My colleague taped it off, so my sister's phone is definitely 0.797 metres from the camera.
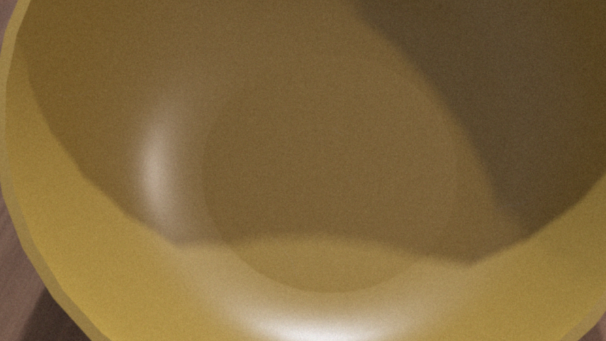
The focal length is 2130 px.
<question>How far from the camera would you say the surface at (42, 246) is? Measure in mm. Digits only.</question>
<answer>515</answer>
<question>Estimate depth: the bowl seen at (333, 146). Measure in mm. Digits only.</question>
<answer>570</answer>
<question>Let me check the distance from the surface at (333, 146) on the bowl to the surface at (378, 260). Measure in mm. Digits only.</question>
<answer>34</answer>
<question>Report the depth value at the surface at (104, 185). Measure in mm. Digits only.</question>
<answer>552</answer>
